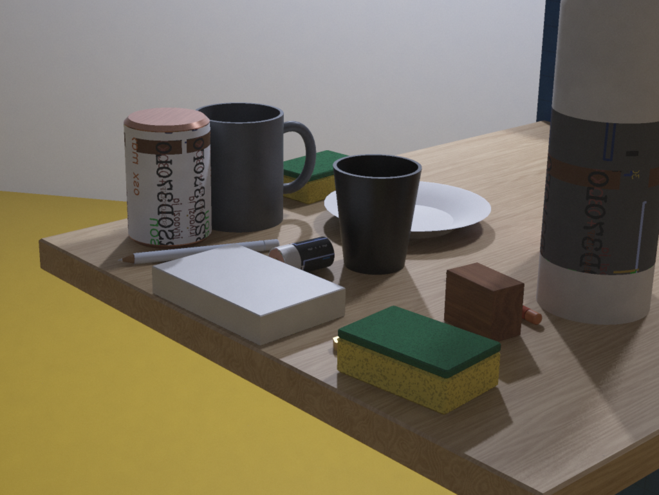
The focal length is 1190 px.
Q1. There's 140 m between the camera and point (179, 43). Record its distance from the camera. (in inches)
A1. That 140 m doesn't fit this picture. I'd estimate 138.9 inches.

